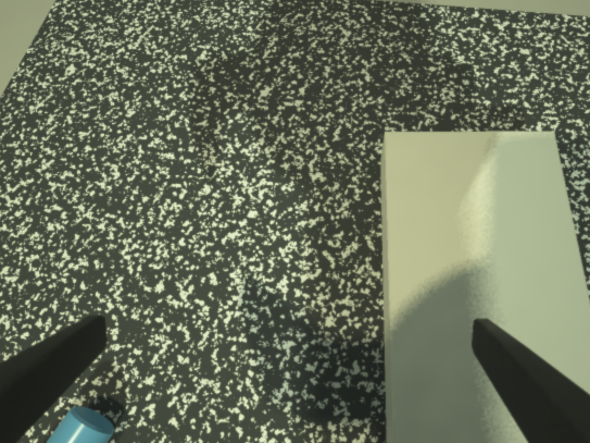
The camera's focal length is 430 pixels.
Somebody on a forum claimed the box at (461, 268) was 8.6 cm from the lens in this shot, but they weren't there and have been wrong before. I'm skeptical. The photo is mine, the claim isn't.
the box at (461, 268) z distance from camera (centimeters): 15.8
